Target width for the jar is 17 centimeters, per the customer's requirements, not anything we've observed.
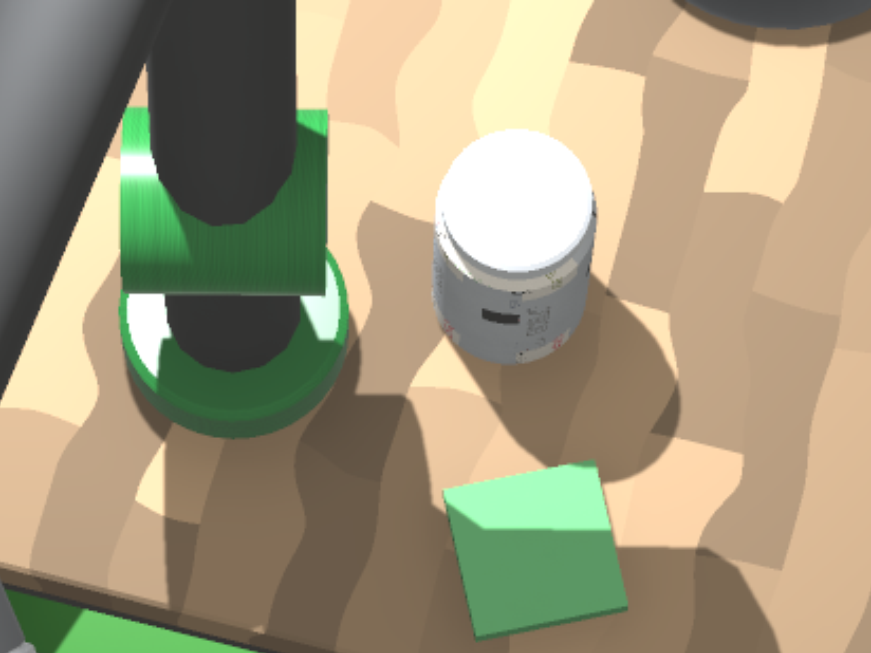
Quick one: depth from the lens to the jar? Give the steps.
Physical span ≈ 6.7 cm
Edge pixels: (433, 242), (592, 249)
Span in the image = √((592 − 433)² + (249 − 242)²) = 159 px
Focal length ≈ 5130 px
Distance = focal length × physical span / span in the image = 5130 × 6.7 / 159 = 216.2 cm
